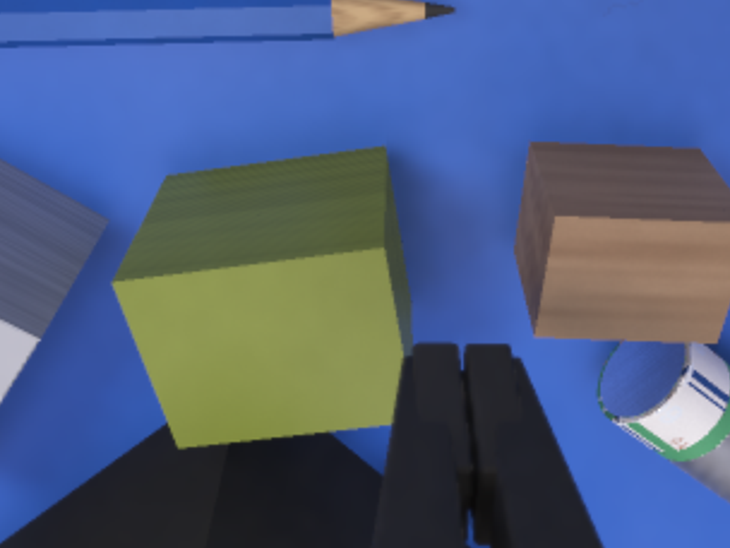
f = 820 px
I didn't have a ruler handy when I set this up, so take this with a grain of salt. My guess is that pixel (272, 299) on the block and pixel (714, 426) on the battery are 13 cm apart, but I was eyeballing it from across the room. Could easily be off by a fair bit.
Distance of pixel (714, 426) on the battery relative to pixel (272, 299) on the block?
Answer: approximately 10 cm
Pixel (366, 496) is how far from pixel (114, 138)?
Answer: approximately 10.4 cm
